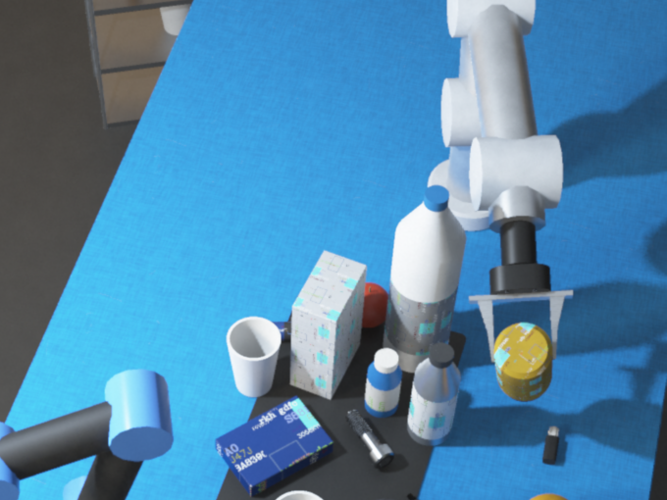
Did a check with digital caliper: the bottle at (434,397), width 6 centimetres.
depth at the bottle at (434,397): 198 centimetres
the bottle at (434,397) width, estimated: 6 centimetres
